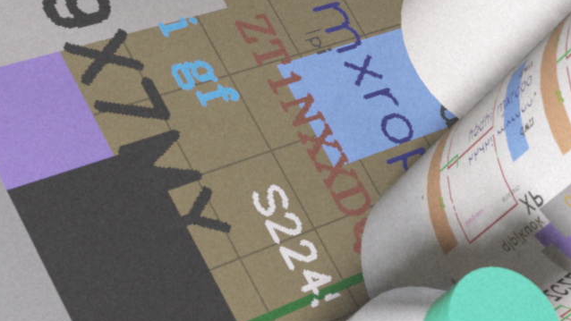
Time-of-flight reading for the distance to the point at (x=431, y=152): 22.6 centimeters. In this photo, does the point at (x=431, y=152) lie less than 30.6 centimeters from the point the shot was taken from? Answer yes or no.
yes

